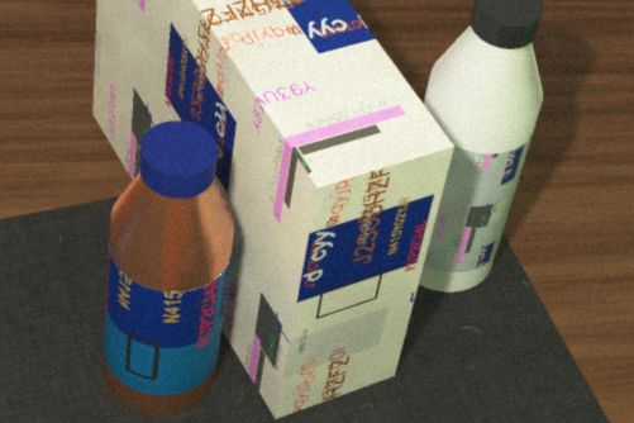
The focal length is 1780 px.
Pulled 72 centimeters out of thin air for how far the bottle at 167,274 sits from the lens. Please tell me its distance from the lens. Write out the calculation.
Physical size ~ 4.9 cm
Edges: (108, 263), (228, 270)
Size in the image = sqrt((228 - 108)**2 + (270 - 263)**2) = 120 px
Depth = focal length * physical size / size in the image = 1780 * 4.9 / 120 = 72.7 cm
